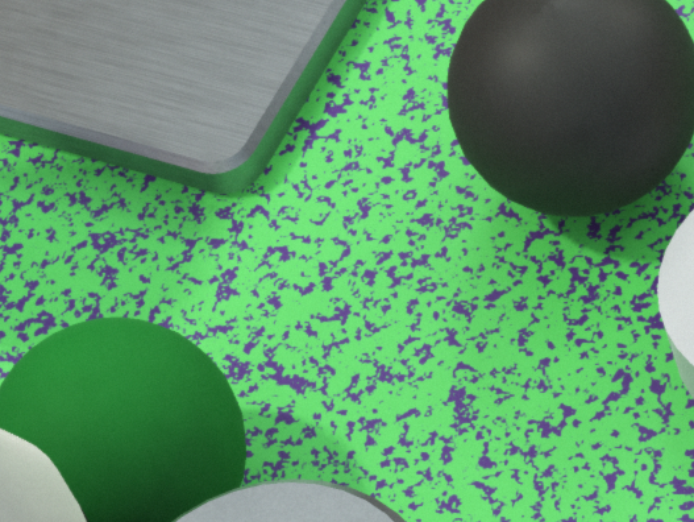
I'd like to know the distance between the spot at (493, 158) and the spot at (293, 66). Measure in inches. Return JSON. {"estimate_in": 3.2}
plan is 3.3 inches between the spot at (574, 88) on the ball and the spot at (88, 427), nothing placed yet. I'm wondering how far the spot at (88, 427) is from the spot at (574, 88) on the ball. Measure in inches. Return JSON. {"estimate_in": 5}
